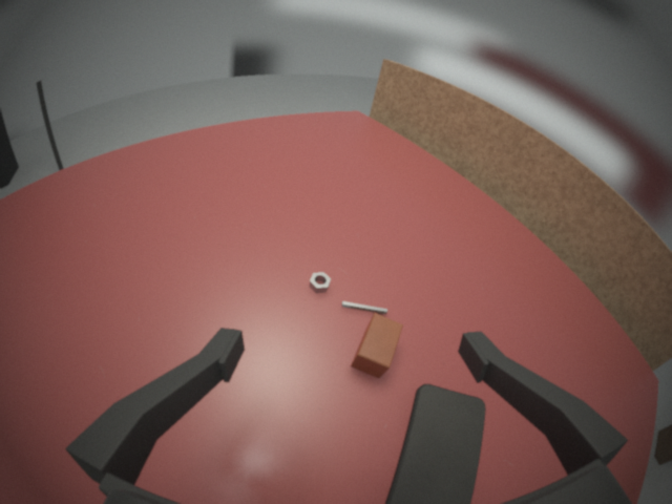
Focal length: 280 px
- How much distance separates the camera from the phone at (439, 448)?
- 182 mm
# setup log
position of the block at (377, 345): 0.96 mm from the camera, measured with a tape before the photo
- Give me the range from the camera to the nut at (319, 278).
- 295 mm
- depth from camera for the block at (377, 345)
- Roughly 222 mm. The 0.96 mm figure must have the wrong number or unit.
